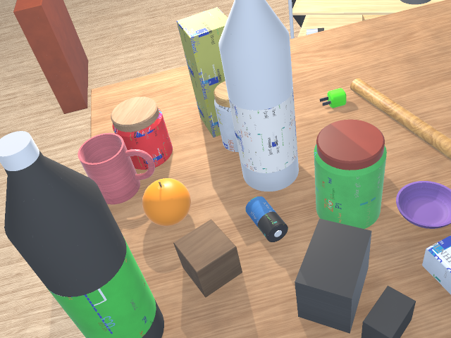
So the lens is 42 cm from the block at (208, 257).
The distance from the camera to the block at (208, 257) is 42 cm.
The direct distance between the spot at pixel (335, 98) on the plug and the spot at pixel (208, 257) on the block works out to 29 cm.
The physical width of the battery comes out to 2 cm.
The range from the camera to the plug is 60 cm.
